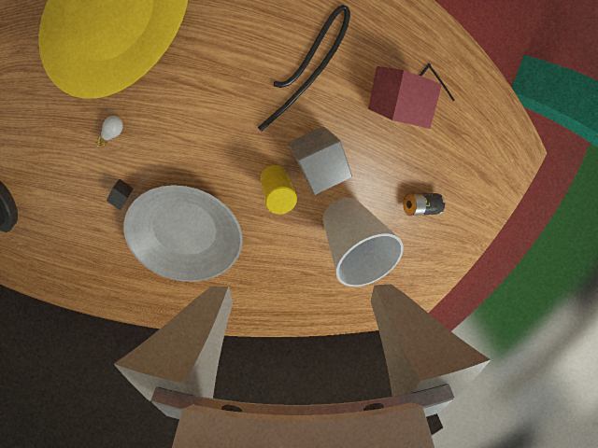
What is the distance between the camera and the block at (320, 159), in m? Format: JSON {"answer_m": 0.215}
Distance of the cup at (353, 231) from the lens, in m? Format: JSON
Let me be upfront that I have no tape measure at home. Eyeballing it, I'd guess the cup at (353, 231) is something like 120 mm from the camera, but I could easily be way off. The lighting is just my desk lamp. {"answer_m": 0.251}
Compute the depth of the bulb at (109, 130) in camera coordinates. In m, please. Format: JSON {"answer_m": 0.17}
